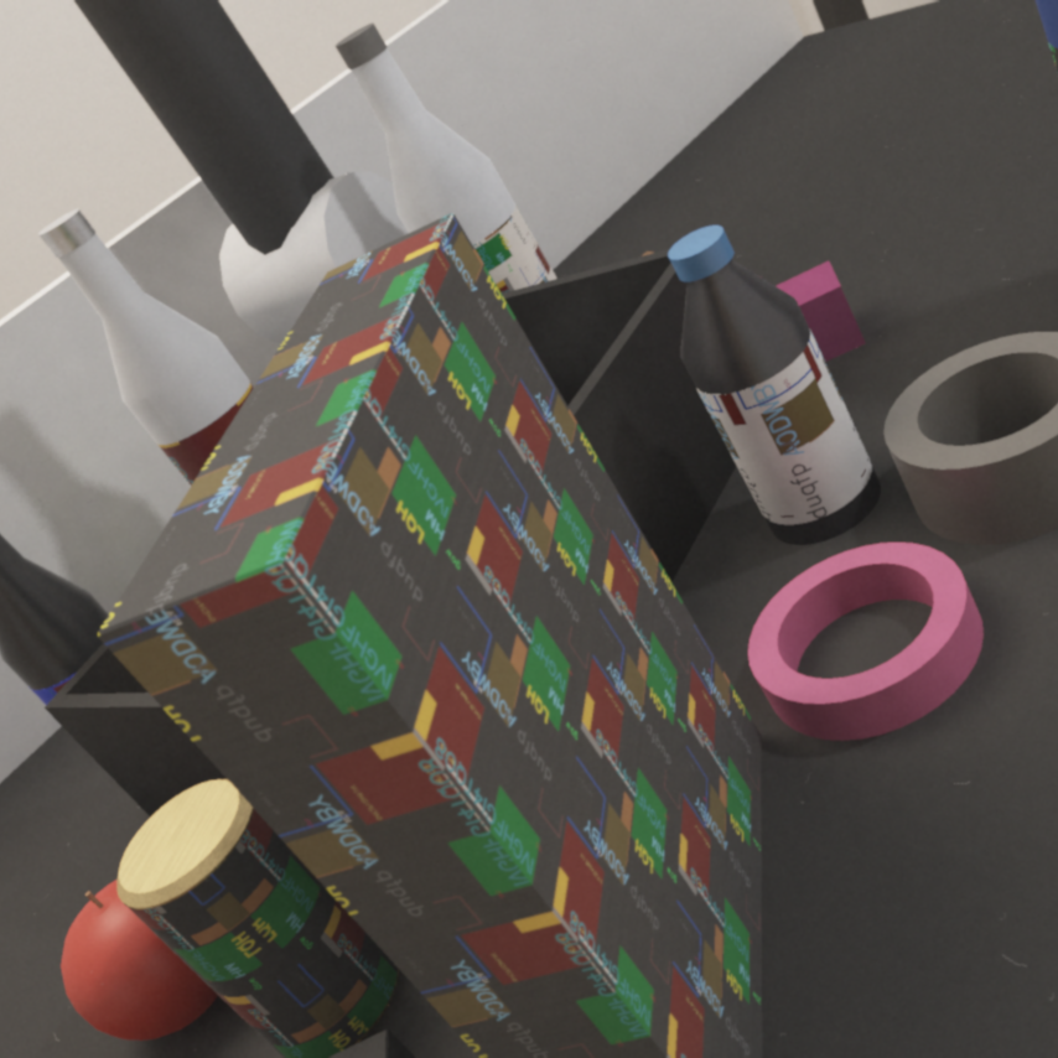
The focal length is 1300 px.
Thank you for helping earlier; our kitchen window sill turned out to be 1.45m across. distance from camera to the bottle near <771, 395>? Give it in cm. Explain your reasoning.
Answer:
Physical size ≈ 17.8 cm
Edge pixels: (690, 233), (840, 533)
Size in pixels = √((840 - 690)² + (533 - 233)²) = 335 px
Depth = focal length × physical size / size in pixels = 1300 × 17.8 / 335 = 69.1 cm
